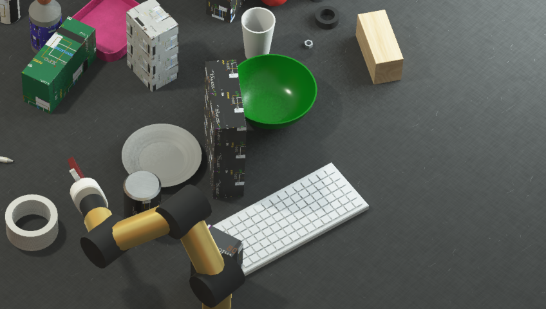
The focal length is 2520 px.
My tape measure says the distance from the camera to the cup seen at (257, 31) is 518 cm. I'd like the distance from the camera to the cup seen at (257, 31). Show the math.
Depth ≈ 518.0 cm (given)
There's nothing to calculate: the depth is 518.0 cm.
